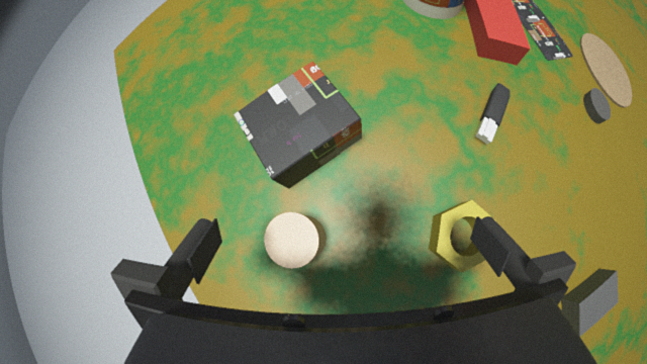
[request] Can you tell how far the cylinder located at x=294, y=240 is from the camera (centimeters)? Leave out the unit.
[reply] 14
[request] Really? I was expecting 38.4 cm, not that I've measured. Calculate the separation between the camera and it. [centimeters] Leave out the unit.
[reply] 14
